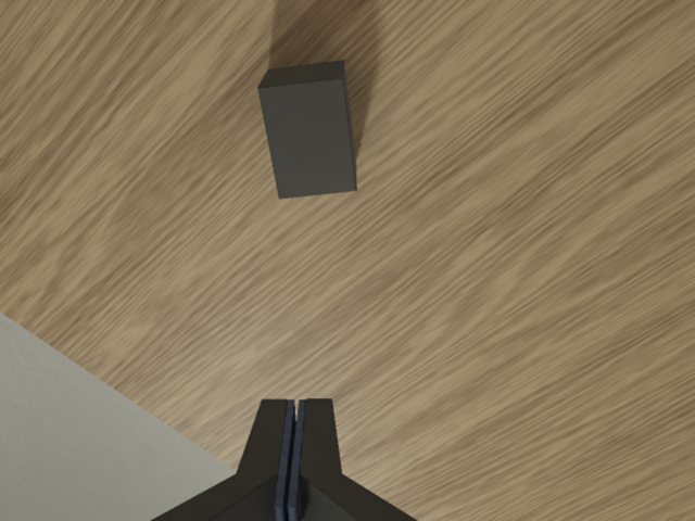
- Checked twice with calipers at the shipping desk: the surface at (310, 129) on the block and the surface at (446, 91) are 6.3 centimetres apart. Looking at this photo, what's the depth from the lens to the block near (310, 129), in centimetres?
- It's 21 centimetres away.
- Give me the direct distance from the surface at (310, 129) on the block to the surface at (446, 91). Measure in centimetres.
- No need to estimate: it's 6.3 centimetres.
